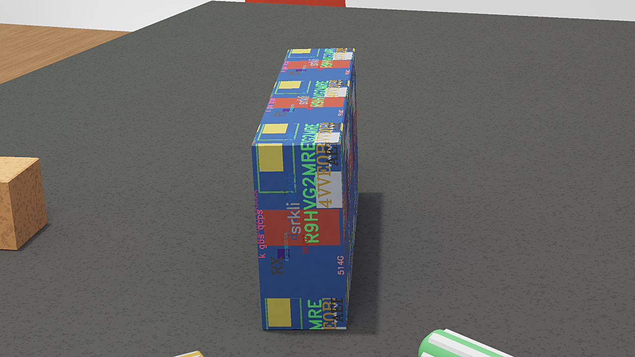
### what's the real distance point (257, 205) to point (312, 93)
8.7 centimetres

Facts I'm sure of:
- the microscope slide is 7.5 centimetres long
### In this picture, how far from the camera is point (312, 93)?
57.1 centimetres

